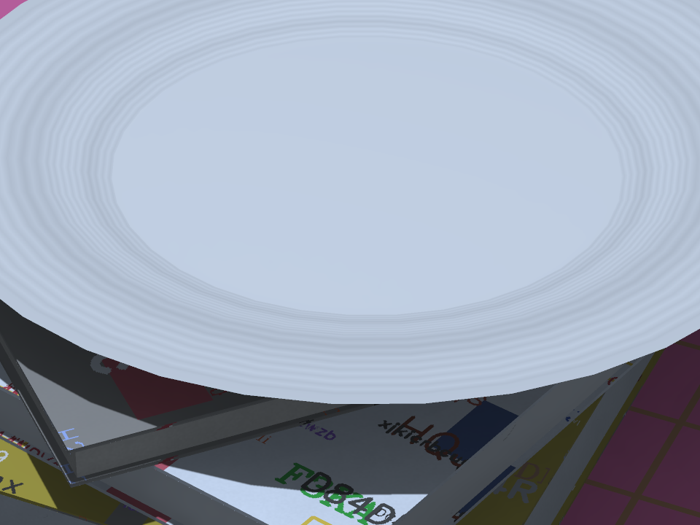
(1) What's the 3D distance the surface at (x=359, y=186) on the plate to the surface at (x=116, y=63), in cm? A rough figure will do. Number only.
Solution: 8
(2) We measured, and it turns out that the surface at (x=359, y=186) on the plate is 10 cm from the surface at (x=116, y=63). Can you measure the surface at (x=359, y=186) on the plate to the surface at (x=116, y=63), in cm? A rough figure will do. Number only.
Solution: 10
